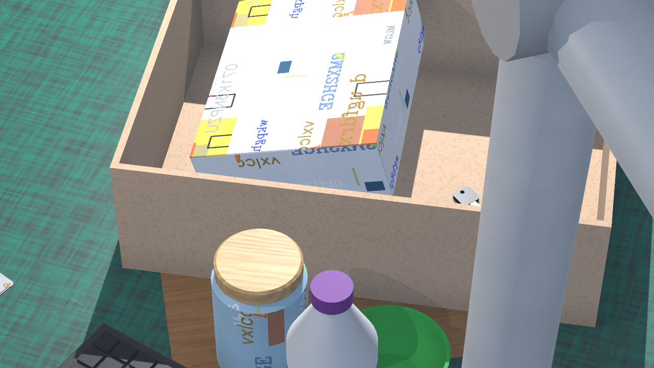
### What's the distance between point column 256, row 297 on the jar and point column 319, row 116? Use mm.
Just about 208 mm.

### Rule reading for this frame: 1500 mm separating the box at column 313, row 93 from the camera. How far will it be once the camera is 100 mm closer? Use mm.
It works out to 1400 mm.

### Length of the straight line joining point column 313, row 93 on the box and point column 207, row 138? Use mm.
Straight line: 98 mm.

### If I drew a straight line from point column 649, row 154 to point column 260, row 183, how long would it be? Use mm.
It comes to 728 mm.

